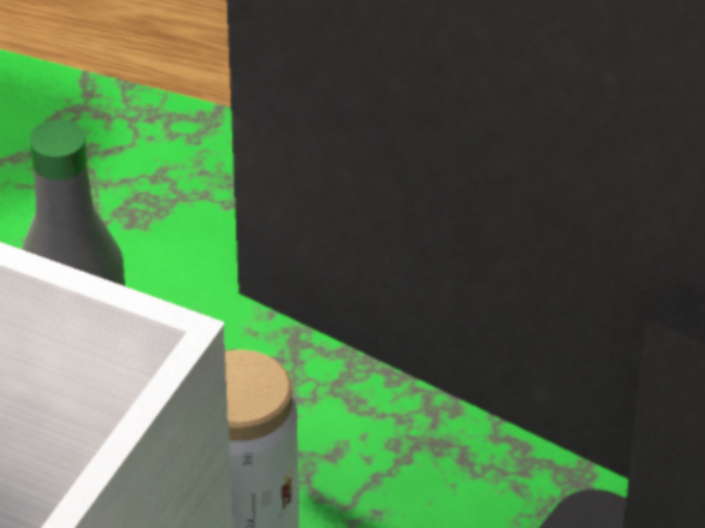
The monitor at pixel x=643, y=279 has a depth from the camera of 127cm.
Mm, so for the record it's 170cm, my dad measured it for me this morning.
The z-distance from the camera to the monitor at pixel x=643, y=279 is 170cm.
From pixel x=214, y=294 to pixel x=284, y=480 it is 32cm.
